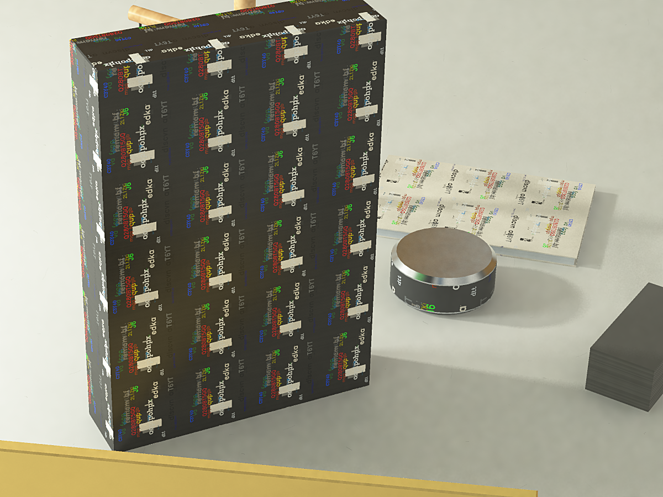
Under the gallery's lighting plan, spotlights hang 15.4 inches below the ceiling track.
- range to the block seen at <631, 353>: 52.3 inches
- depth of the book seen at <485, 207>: 61.4 inches
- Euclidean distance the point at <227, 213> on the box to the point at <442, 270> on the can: 10.5 inches
